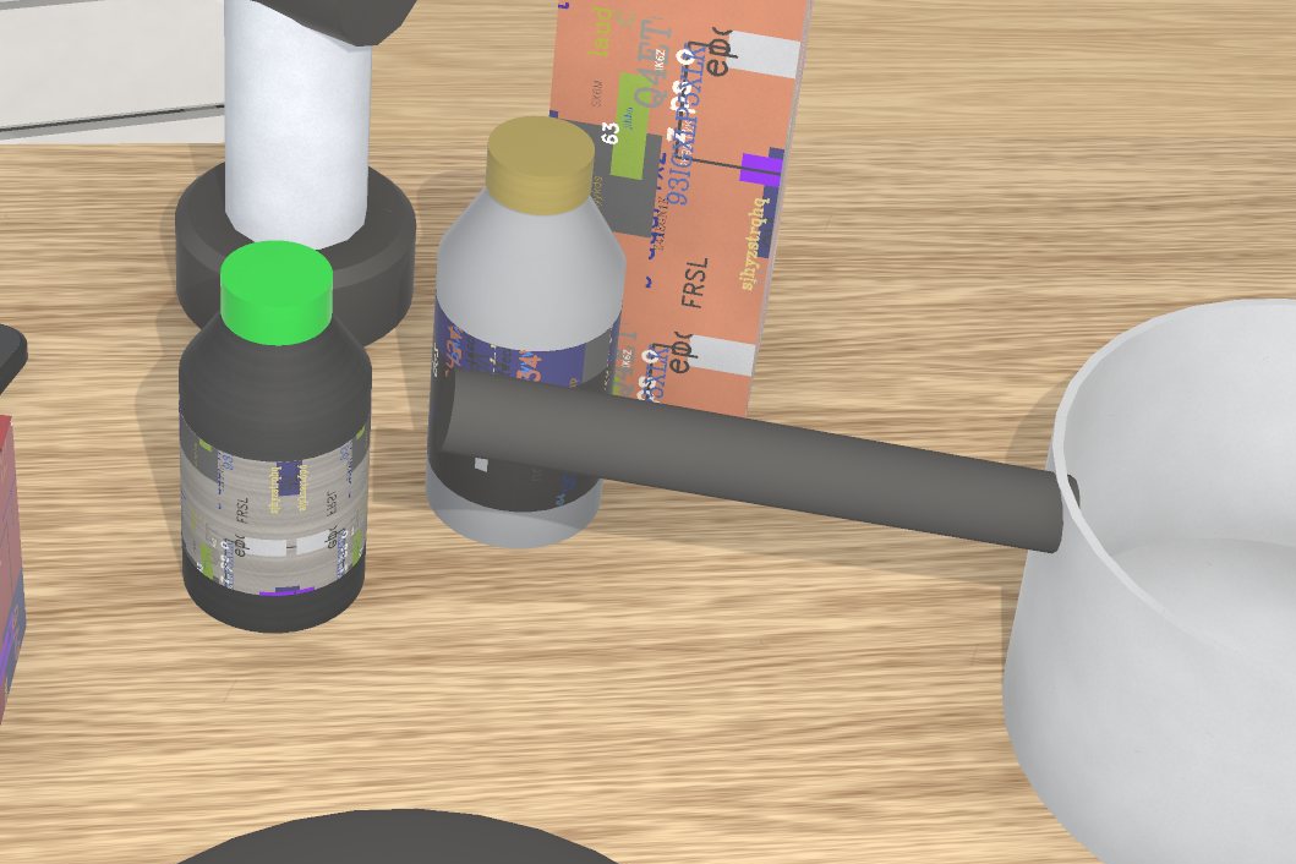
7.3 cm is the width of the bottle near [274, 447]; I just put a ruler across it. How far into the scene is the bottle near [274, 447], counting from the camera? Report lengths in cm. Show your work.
Actual size = 7.3 cm (as stated)
Opposite edges: (180, 436), (370, 436)
Apparent size = 370 - 180 = 190 px
Focal length ~ 2850 px
Distance = focal length * actual size / apparent size = 2850 * 7.3 / 190 = 109.5 cm
